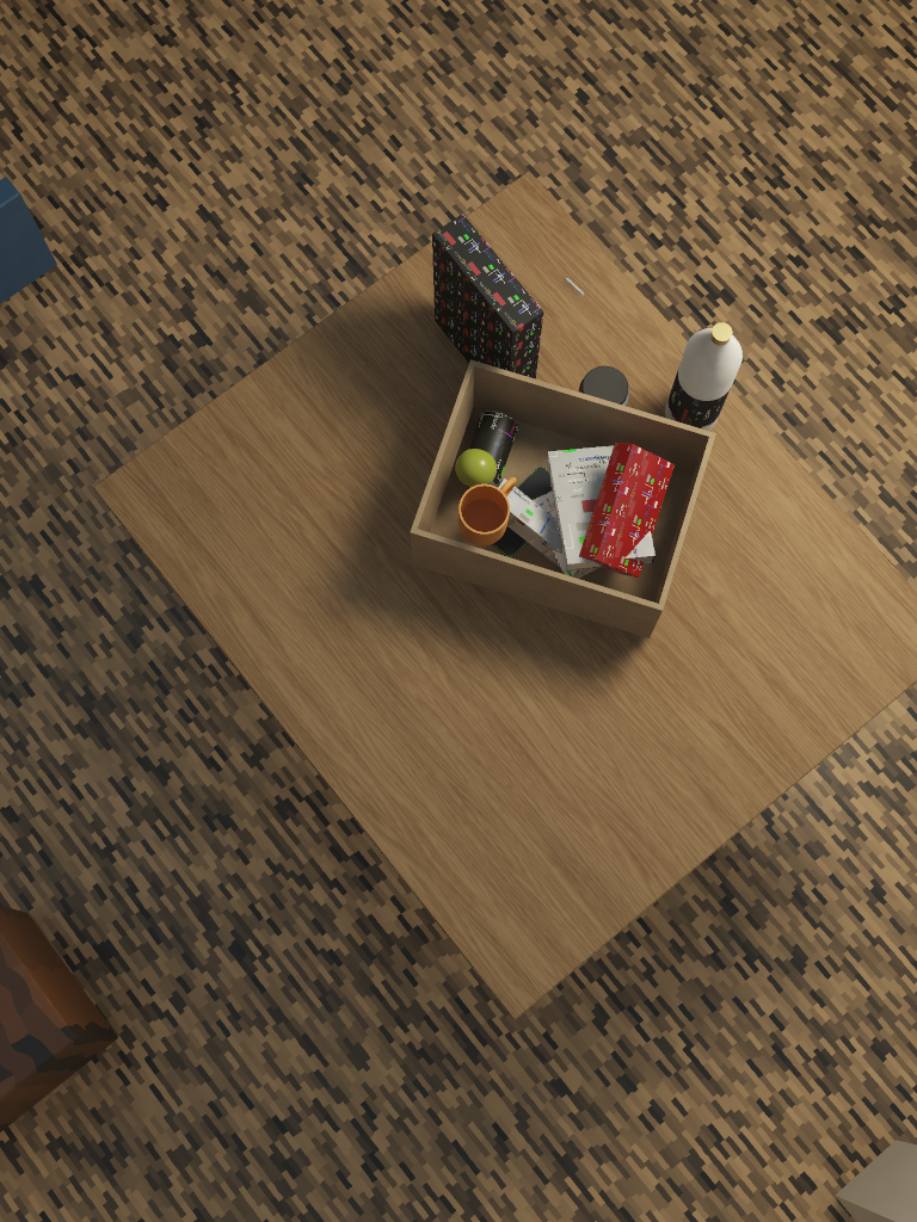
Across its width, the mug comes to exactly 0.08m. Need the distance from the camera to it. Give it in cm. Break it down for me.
Real size ≈ 8.0 cm (as stated)
Opposite edges: (459, 503), (508, 514)
Apparent size = sqrt((508 - 459)^2 + (514 - 503)^2) = 50 px
Focal length ≈ 1540 px
Depth = focal length * real size / apparent size = 1540 * 8.0 / 50 = 246.4 cm
